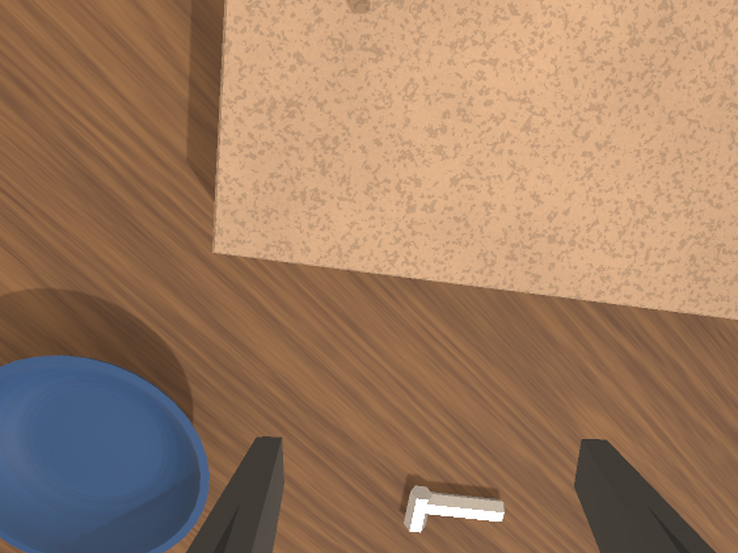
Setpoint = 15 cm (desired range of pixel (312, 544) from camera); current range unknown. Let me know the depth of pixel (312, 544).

That's 23.9 cm.

